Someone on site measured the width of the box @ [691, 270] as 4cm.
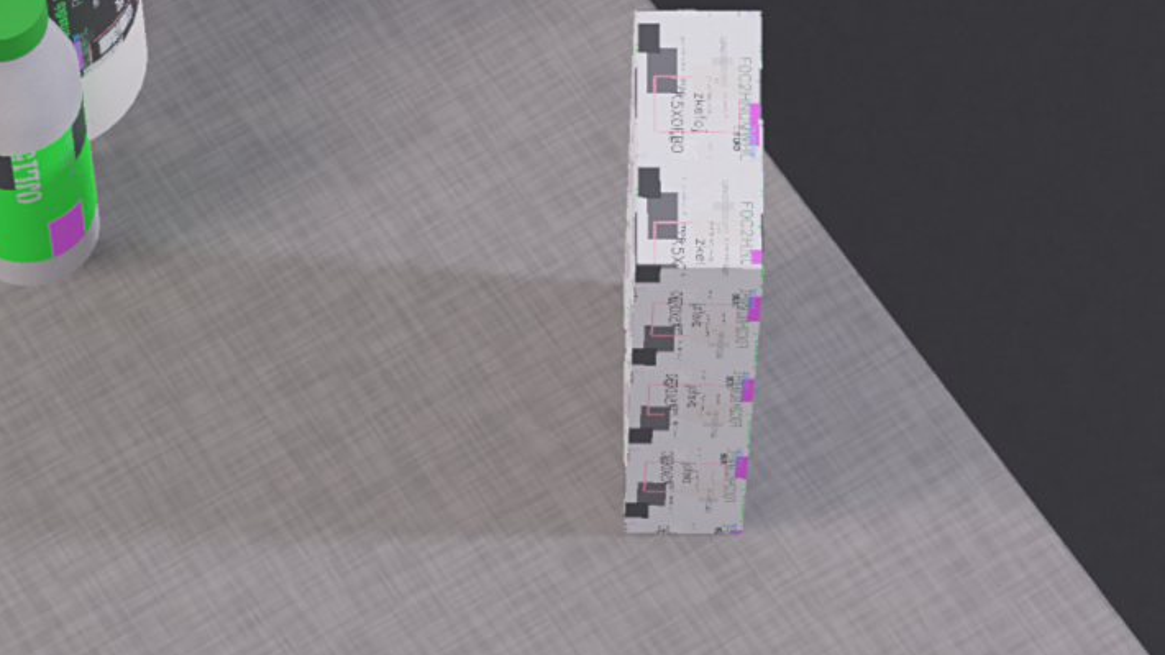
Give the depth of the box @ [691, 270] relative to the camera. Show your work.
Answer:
Real size: about 4.0 cm (your figure)
Opposite edges: (626, 271), (762, 273)
Size in the image = sqrt((762 - 626)^2 + (273 - 271)^2) = 136 px
Focal length: about 5290 px
Depth = focal length * real size / size in the image = 5290 * 4.0 / 136 = 155.6 cm
